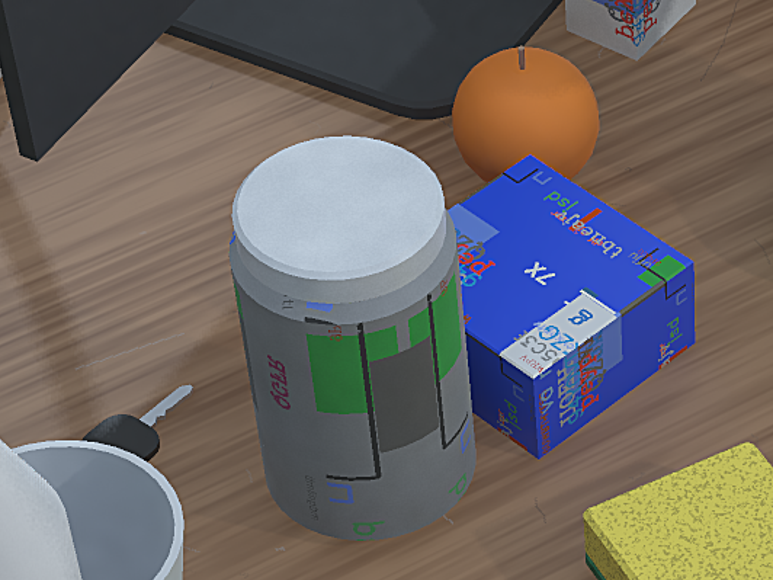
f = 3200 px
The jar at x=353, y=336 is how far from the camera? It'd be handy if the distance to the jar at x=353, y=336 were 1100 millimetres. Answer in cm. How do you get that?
Physical size ~ 7.7 cm
Edge pixels: (246, 353), (463, 322)
Size in pixels = sqrt((463 - 246)**2 + (353 - 322)**2) = 219 px
Distance from the camera = focal length * physical size / size in pixels = 3200 * 7.7 / 219 = 112.5 cm
